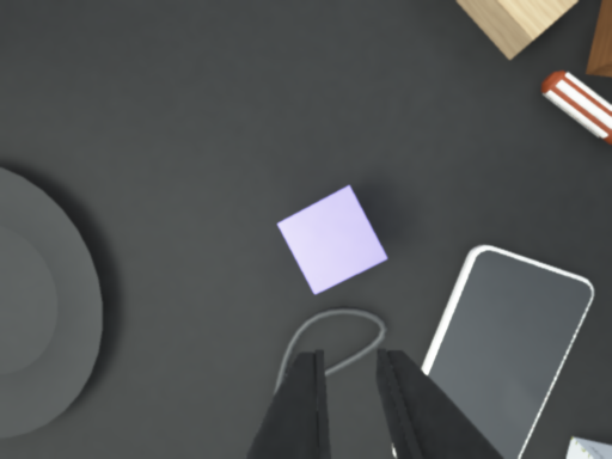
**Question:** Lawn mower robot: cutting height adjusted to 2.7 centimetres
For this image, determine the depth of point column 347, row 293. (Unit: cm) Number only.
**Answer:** 21.4

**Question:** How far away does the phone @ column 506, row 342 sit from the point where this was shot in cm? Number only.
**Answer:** 19.7

